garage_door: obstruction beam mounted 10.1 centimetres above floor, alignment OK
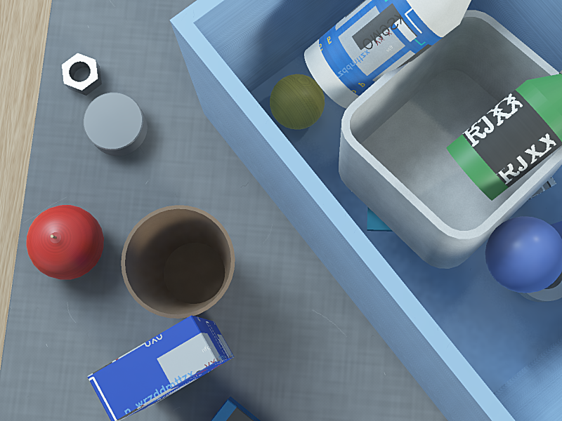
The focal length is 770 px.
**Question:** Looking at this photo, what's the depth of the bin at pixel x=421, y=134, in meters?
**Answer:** Its depth is about 0.638 m.

